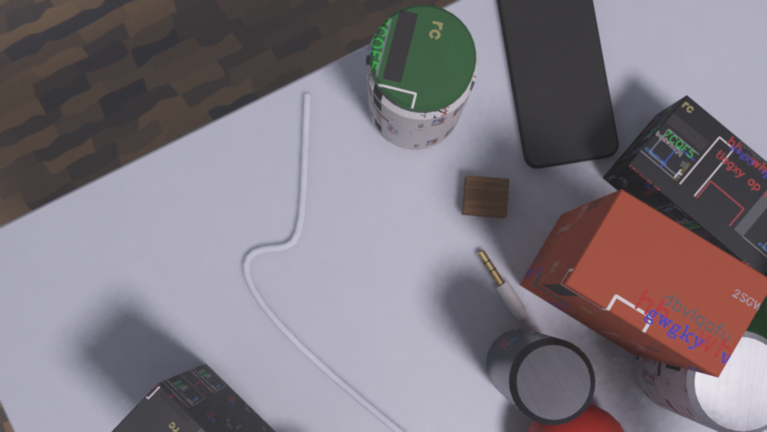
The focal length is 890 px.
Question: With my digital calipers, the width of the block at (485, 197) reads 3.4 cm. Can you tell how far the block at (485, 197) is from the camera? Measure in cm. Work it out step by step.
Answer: Physical span = 3.4 cm, as given
Edge pixels: (463, 194), (507, 198)
Span in pixels = sqrt((507 - 463)**2 + (198 - 194)**2) = 44 px
Depth = focal length * physical span / span in pixels = 890 * 3.4 / 44 = 68.8 cm
